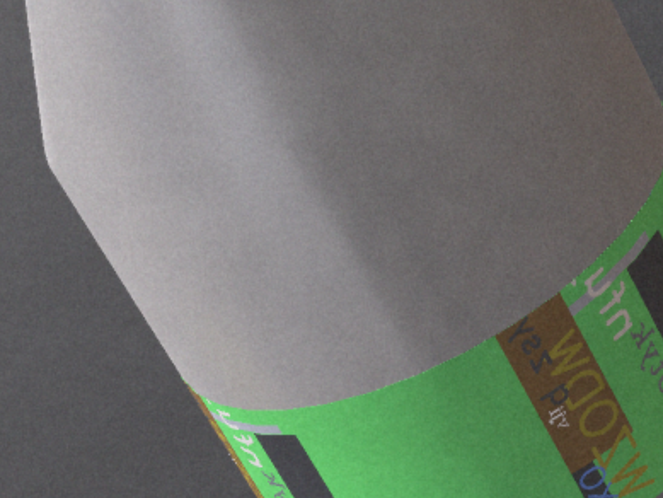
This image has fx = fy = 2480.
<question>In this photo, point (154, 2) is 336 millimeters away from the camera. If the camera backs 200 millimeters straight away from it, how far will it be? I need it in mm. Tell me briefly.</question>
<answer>That comes to 536 millimeters.</answer>
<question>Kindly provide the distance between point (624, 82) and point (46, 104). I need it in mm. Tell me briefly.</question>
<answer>From point (624, 82) to point (46, 104) it is 84 millimeters.</answer>
